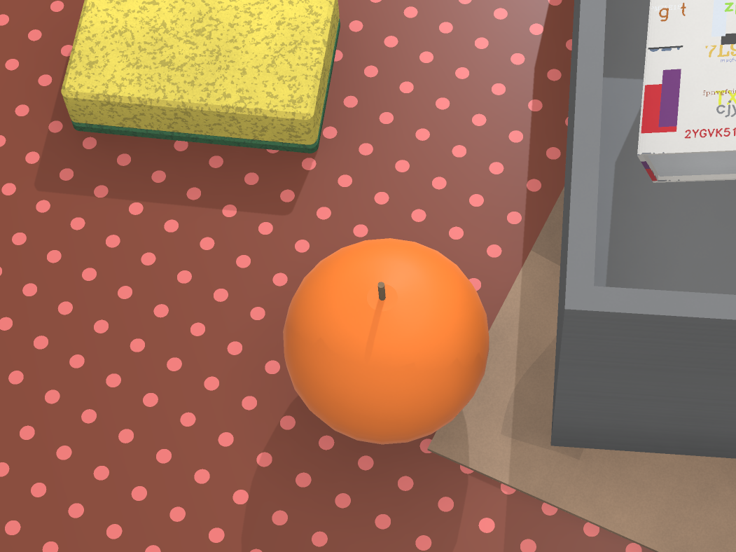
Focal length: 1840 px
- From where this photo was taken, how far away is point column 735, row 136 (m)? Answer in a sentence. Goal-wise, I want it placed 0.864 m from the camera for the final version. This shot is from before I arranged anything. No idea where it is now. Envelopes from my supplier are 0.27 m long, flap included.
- Relative to the camera, point column 735, row 136 sits at a depth of 0.652 m.
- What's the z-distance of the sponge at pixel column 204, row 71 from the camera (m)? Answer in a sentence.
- The scene depth at the sponge at pixel column 204, row 71 is 0.785 m.
